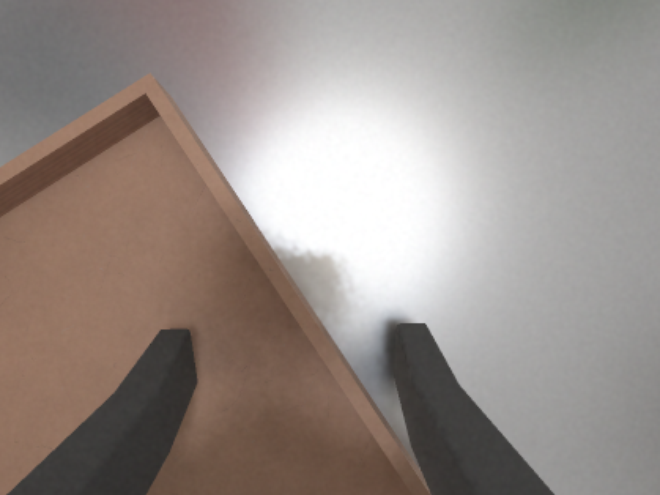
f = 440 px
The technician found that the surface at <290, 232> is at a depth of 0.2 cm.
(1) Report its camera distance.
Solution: That 0.2 cm doesn't fit this picture. I'd estimate 14.7 cm.
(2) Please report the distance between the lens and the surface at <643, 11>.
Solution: approximately 15.3 cm
